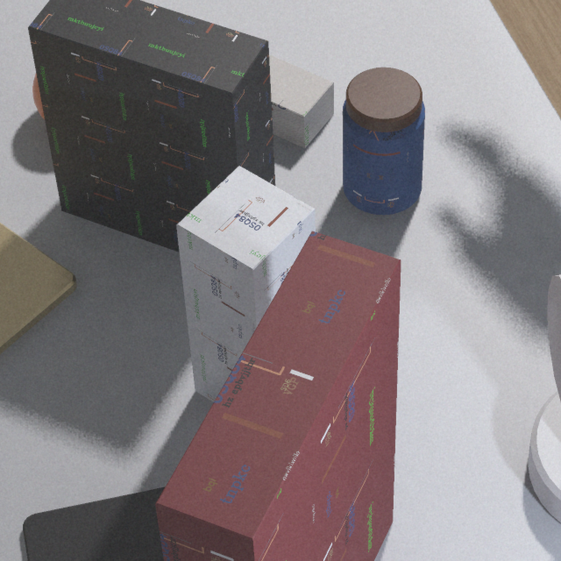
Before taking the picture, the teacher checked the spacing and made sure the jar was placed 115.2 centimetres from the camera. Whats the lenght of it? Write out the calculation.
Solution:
Distance from the camera = 115.2 cm (as stated)
Opposite edges: (383, 67), (383, 214)
Size in the image = 214 − 67 = 147 px
Focal length ≈ 1890 px
Physical size = distance from the camera × size in the image / focal length = 115.2 × 147 / 1890 = 9.0 cm
